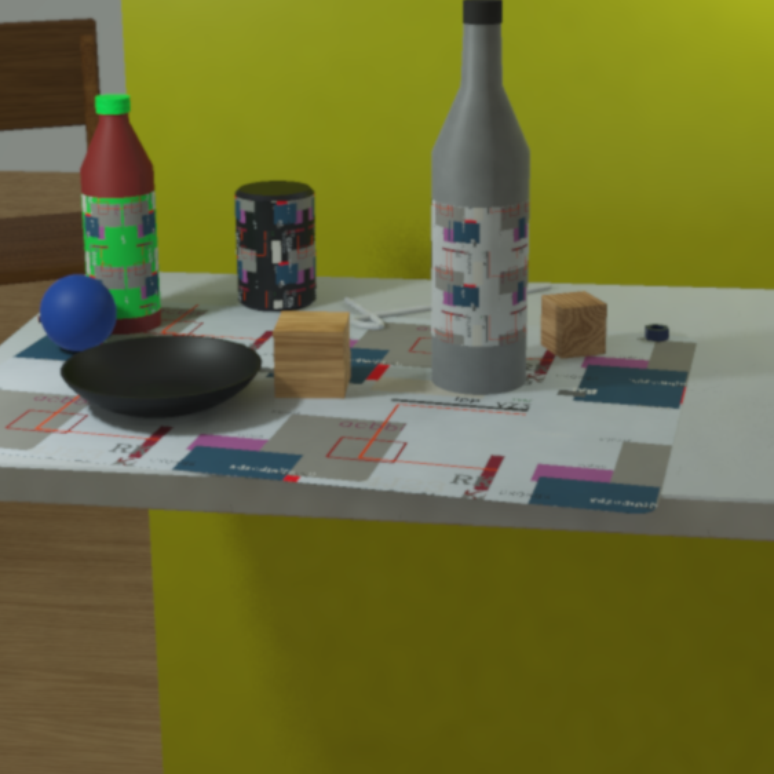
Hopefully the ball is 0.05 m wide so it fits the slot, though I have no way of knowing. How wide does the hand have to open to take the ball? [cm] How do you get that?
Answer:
Depth ≈ 135.9 cm
Edge pixels: (51, 339), (104, 286)
Size in pixels = sqrt((104 - 51)^2 + (339 - 286)^2) = 75 px
Focal length ≈ 1610 px
Physical size = depth * size in pixels / focal length = 135.9 * 75 / 1610 = 6.3 cm
